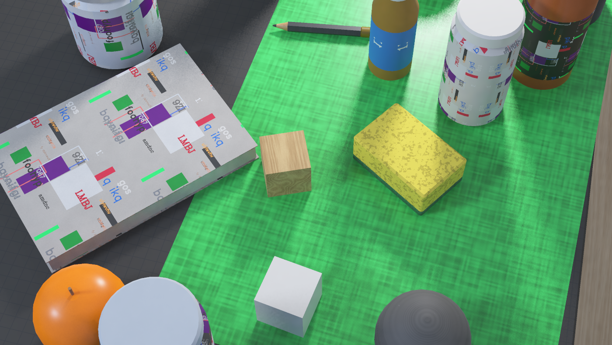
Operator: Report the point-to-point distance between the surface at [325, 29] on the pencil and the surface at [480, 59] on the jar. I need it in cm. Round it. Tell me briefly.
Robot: Around 19 cm, point to point.
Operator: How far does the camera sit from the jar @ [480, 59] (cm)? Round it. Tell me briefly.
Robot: The jar @ [480, 59] sits about 76 cm away.
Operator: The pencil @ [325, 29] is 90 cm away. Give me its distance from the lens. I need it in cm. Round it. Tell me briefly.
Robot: From what you told me, 90 cm.
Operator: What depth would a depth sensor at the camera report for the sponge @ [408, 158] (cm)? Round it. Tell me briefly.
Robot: That's 79 cm.
